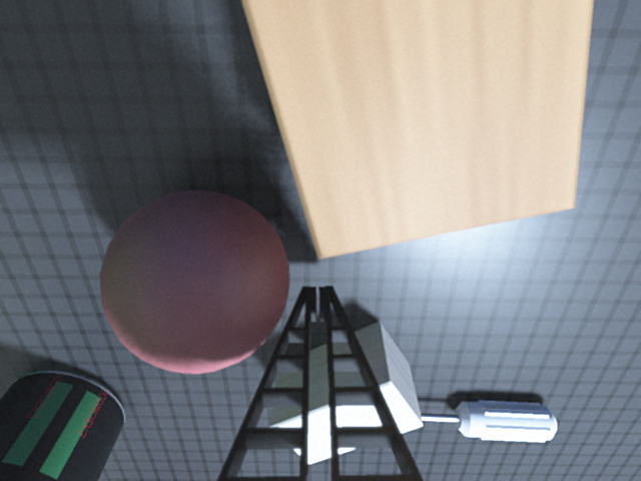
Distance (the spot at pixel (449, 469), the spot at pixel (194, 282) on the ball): 20.1 cm
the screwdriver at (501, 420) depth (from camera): 18.3 cm
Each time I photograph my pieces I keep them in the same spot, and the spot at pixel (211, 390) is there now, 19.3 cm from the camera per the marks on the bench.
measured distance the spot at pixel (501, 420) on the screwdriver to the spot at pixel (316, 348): 9 cm
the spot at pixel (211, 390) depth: 19.3 cm
